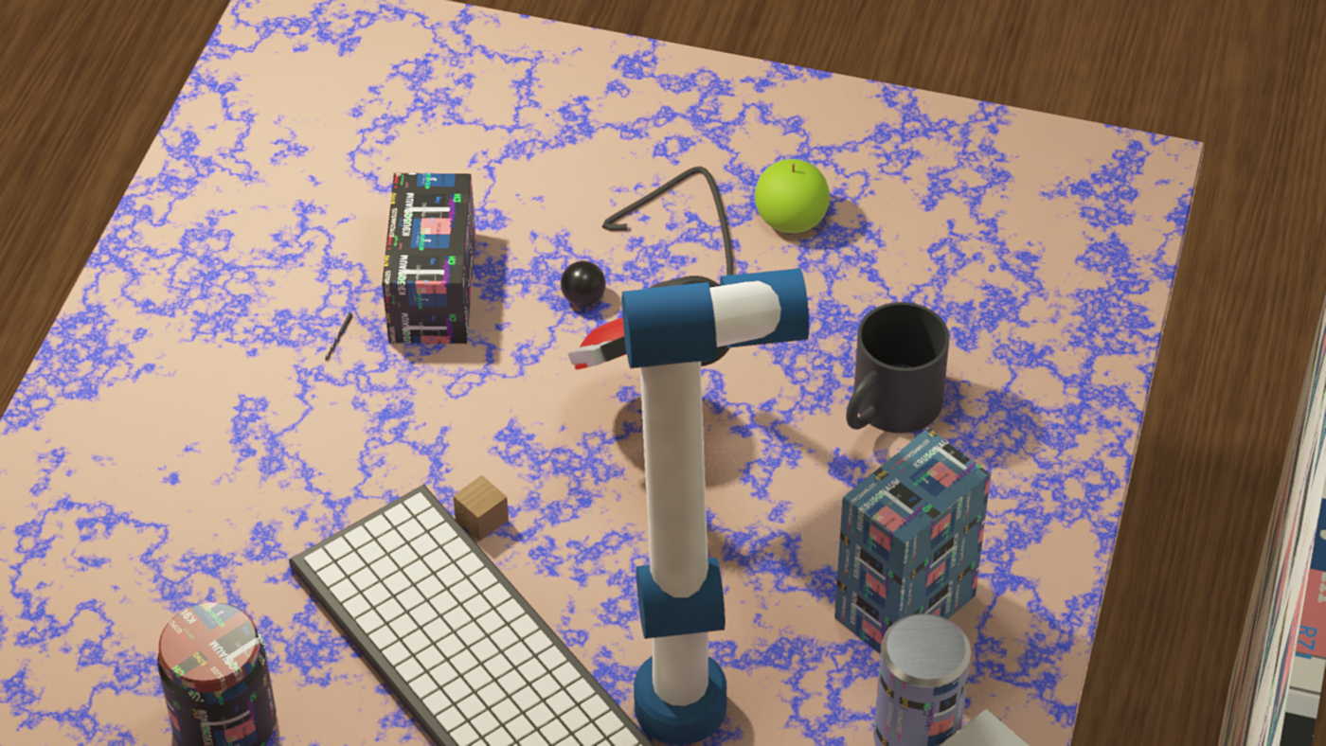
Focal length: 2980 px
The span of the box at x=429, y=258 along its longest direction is 15 centimeters.
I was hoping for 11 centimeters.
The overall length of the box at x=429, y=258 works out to 15 centimeters.
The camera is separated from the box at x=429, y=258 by 251 centimeters.
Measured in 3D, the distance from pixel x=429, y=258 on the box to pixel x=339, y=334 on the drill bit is 11 centimeters.
